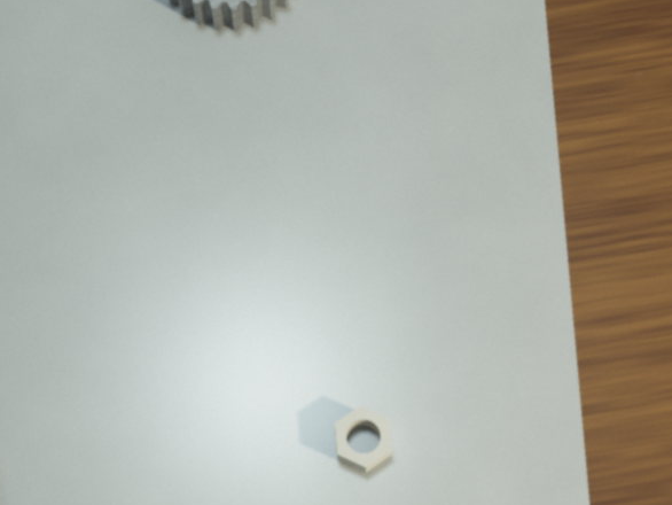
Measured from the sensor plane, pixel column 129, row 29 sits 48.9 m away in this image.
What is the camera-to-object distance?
That 48.9 m doesn't fit this picture. I'd estimate 48.9 cm.
